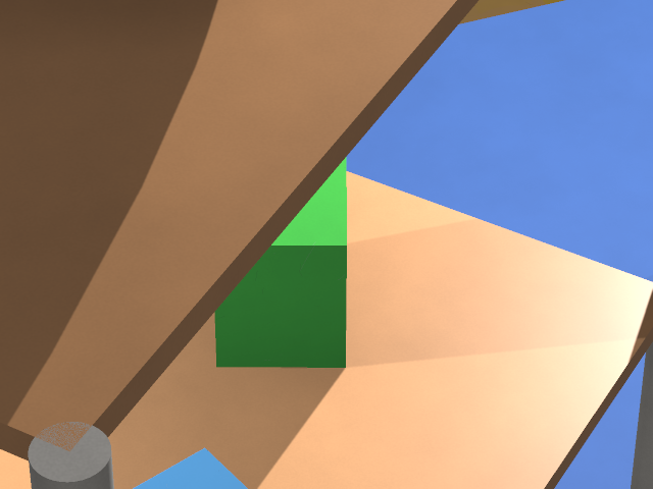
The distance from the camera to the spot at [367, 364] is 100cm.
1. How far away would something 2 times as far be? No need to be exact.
200cm
